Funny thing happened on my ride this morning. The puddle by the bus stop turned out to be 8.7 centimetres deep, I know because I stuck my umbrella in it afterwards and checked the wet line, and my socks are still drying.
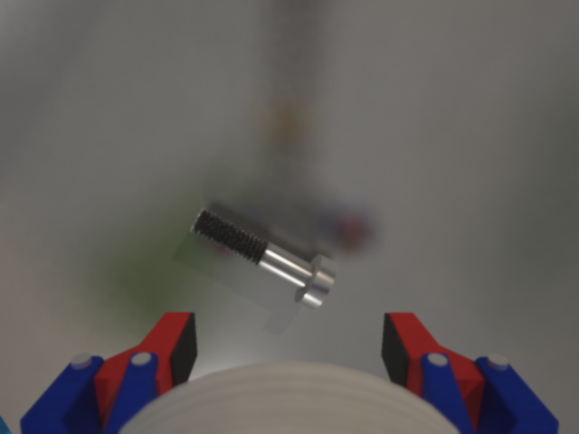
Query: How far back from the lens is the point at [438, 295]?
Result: 17.6 centimetres
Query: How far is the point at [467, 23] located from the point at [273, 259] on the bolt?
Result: 12.1 centimetres
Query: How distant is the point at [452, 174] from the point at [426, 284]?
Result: 5.1 centimetres
